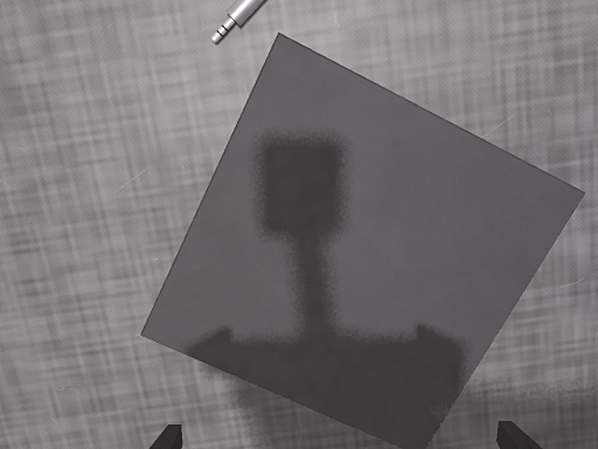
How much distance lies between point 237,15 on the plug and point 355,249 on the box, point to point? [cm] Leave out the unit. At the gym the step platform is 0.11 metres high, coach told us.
12.1
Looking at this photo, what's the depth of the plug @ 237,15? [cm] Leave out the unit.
23.6
